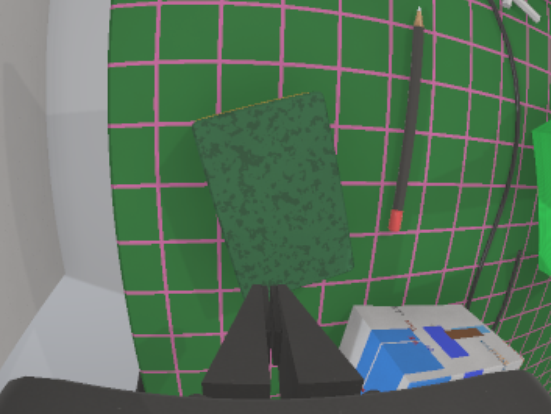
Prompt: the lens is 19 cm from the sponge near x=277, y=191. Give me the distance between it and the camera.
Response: That's 19 cm.

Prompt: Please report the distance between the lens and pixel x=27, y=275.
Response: It's 75.1 cm away.

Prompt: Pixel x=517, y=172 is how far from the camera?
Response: That's 26.6 cm.

